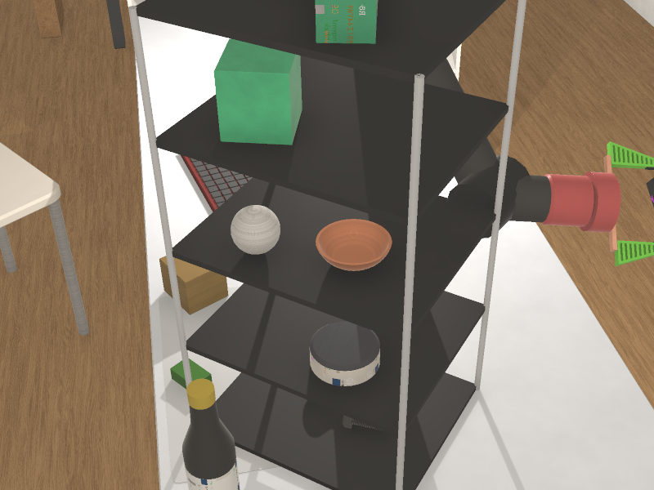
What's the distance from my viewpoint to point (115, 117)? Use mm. 3413 mm
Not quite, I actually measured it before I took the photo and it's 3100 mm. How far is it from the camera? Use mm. 3100 mm
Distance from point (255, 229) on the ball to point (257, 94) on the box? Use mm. 148 mm
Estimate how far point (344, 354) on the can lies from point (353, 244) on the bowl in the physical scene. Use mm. 120 mm
